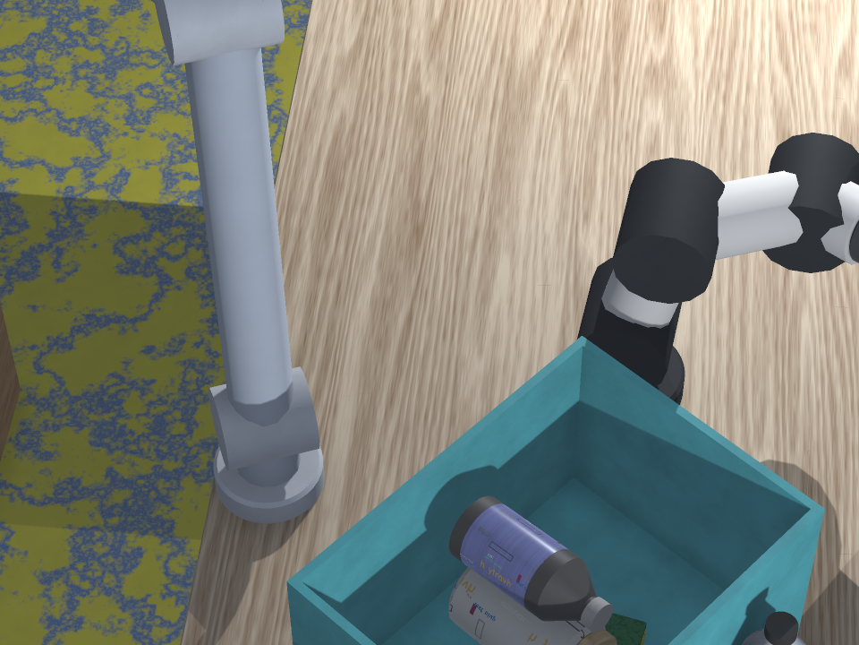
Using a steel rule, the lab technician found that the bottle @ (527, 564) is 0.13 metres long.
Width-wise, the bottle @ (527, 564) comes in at 0.05 metres.
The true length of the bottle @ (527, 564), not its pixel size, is 0.13 metres.
